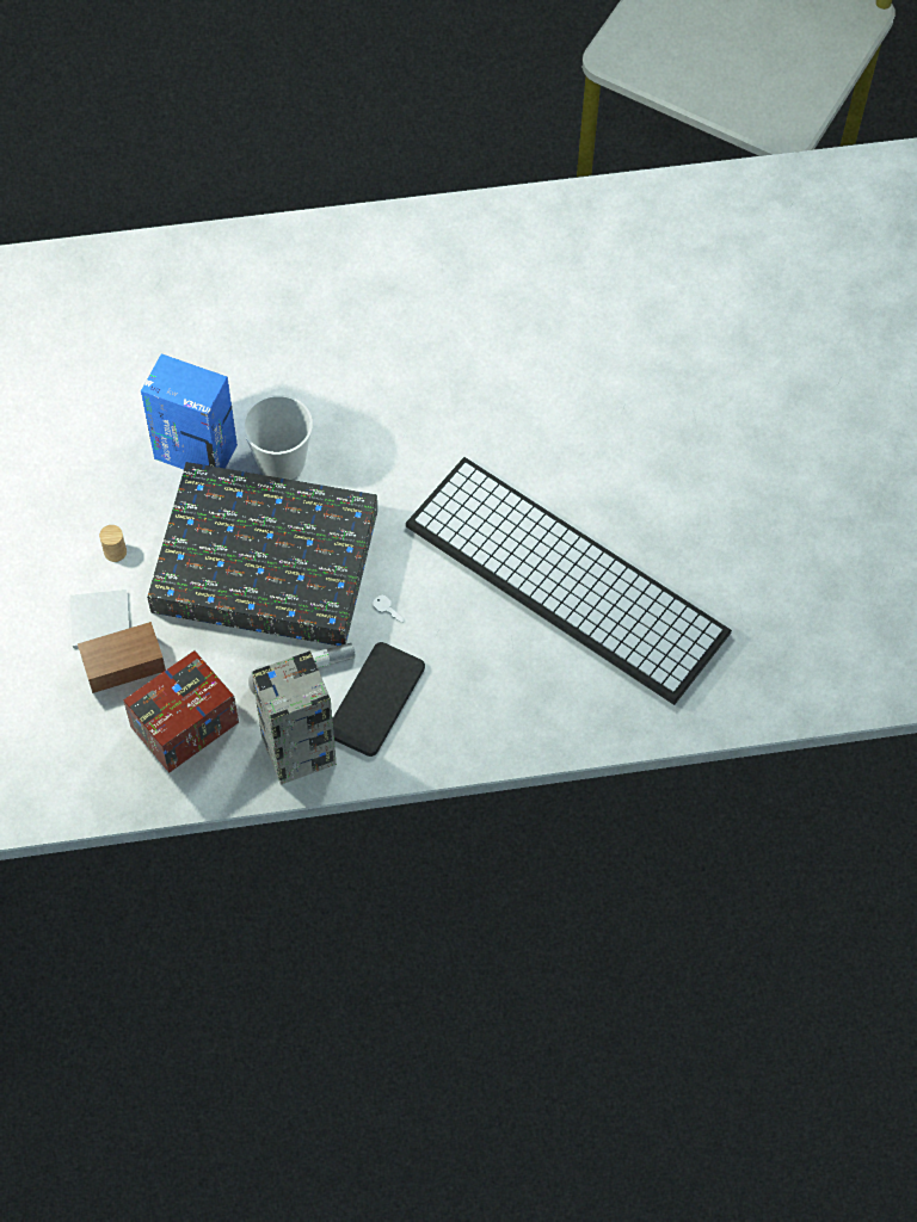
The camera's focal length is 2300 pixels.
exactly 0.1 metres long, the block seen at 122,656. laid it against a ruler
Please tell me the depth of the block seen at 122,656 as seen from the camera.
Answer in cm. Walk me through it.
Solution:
Actual span ≈ 10.0 cm, as given
Opposite edges: (85, 668), (157, 646)
Apparent span = √((157 − 85)² + (668 − 646)²) = 75 px
Depth = focal length × actual span ÷ apparent span = 2300 × 10.0 ÷ 75 = 306.7 cm
